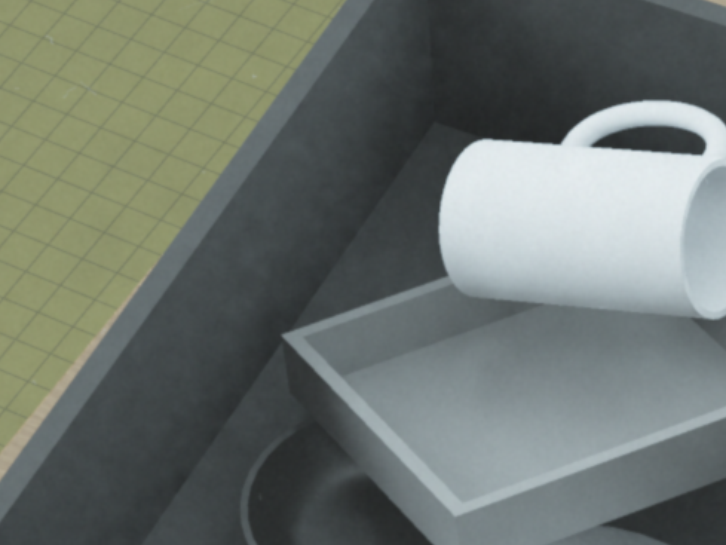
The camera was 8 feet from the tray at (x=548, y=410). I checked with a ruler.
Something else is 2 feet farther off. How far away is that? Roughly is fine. 10 feet.
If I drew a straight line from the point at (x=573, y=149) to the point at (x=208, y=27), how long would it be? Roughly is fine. 4 feet.
